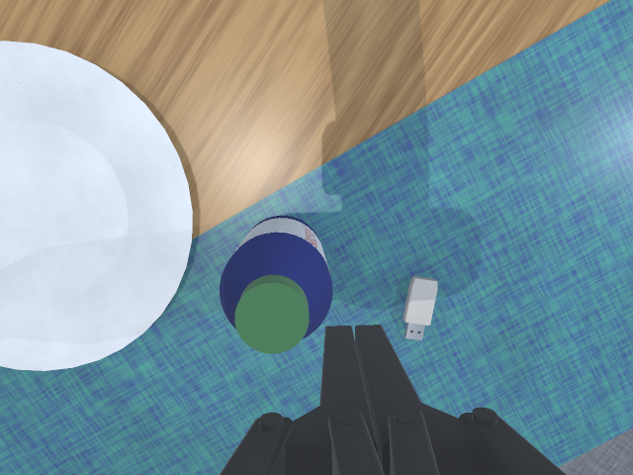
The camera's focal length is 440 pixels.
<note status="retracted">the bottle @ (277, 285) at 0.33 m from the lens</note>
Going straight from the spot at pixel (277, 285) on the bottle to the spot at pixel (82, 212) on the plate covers 0.179 m.
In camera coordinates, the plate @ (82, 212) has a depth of 0.287 m.
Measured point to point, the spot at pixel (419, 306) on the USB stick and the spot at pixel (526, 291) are 0.079 m apart.
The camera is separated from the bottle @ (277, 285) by 0.176 m.
